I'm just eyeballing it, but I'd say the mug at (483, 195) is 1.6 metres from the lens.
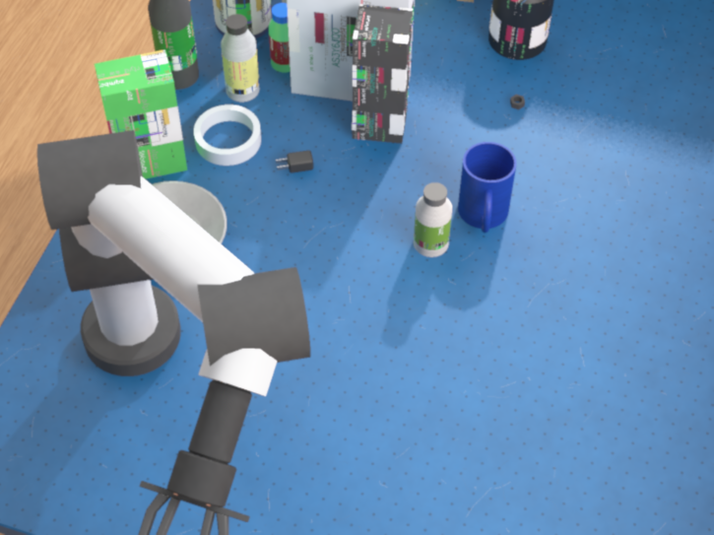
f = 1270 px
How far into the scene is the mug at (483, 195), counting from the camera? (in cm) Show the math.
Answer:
True size ≈ 11.5 cm
Edges: (480, 228), (492, 142)
Apparent size = √((492 - 480)² + (228 - 142)²) = 87 px
Distance from the camera = focal length × true size / apparent size = 1270 × 11.5 / 87 = 167.9 cm
